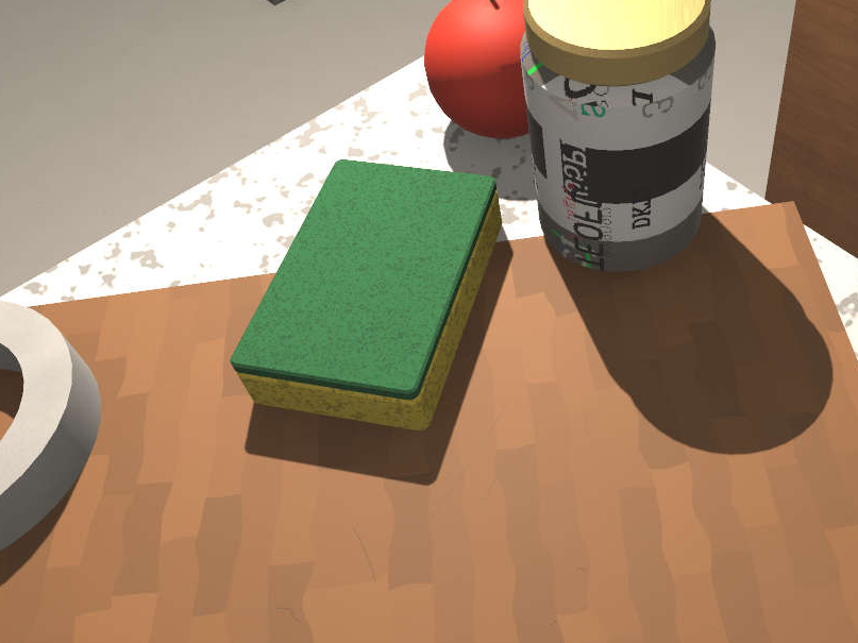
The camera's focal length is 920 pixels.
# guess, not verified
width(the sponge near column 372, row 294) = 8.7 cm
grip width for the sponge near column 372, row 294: 7.9 cm
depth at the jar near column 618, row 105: 32 cm
